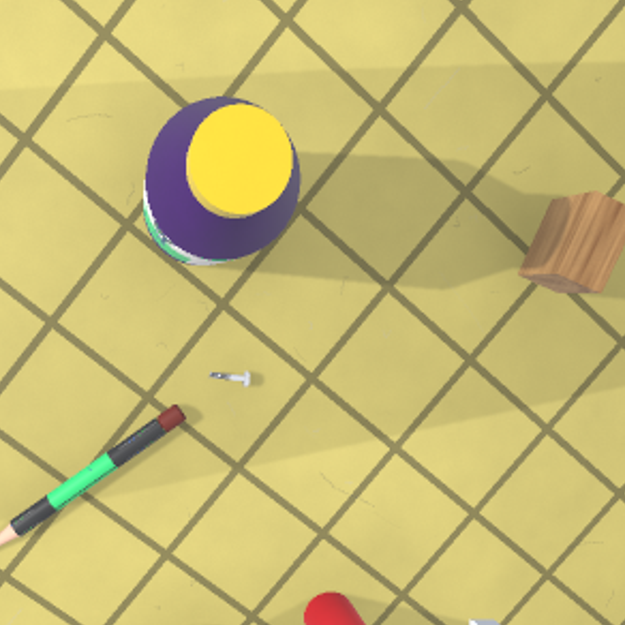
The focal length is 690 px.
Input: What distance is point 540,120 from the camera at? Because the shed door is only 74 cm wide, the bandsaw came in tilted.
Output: 36.7 cm
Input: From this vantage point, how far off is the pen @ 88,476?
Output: 30.8 cm
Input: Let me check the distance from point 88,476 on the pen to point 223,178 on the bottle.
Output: 17.5 cm
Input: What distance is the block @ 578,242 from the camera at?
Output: 33.8 cm
